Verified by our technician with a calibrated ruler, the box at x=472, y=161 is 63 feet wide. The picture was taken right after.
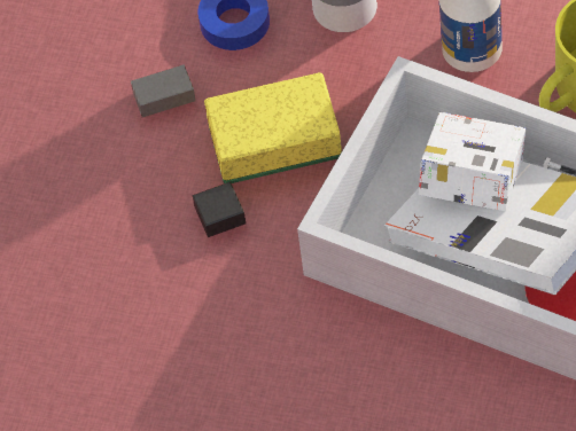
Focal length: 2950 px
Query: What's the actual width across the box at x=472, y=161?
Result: It looks closer to 0.3 feet, so I'd double-check that 63 feet.
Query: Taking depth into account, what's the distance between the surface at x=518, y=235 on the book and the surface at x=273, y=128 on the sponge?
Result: ~0.8 feet.
